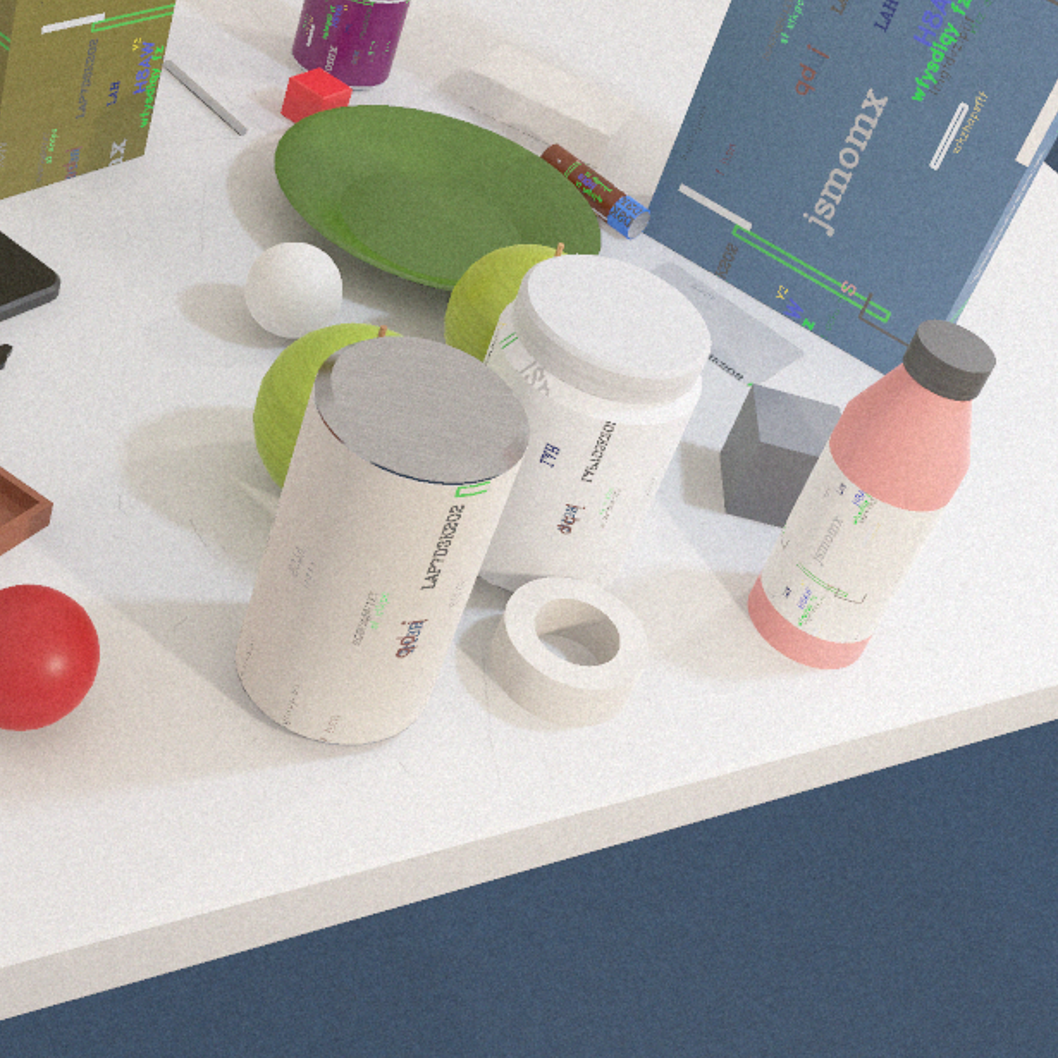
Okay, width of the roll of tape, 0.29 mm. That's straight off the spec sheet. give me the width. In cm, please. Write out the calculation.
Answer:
0.29 mm can't be right, so I'll go by the picture.
Distance from the camera ≈ 58.4 cm
Opposite edges: (501, 621), (635, 683)
Size in the image = sqrt((635 - 501)^2 + (683 - 621)^2) = 148 px
Focal length ≈ 1690 px
Actual size = distance from the camera * size in the image / focal length = 58.4 * 148 / 1690 = 5.1 cm
